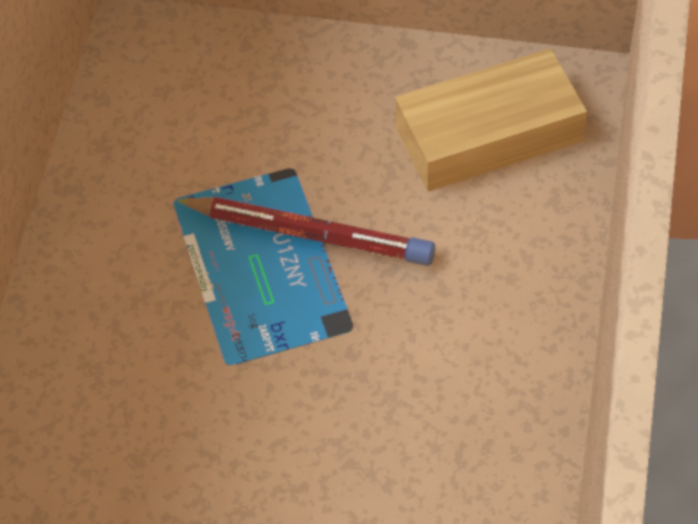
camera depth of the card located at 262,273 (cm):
75
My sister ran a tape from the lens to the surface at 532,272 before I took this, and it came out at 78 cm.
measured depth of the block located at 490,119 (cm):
79.8
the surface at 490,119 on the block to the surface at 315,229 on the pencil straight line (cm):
9.2
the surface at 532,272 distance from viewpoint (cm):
78
